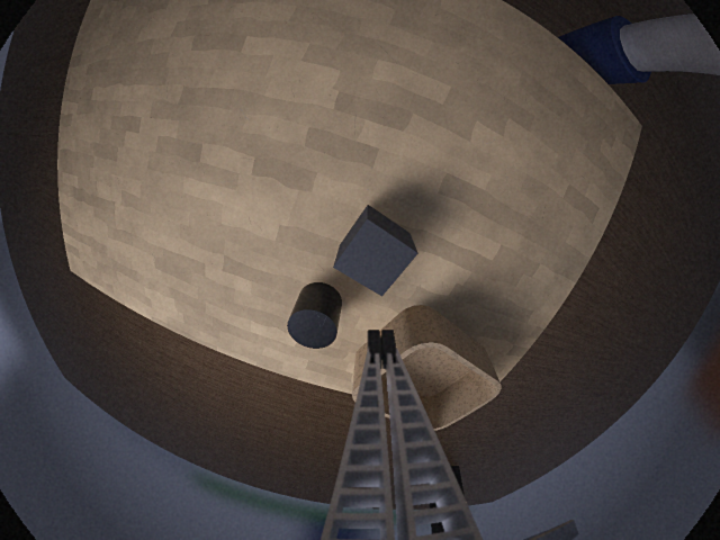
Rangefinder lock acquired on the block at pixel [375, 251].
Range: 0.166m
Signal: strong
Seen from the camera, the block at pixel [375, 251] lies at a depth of 0.166m.
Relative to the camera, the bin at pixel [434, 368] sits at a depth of 0.267m.
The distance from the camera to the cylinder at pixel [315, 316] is 0.191m.
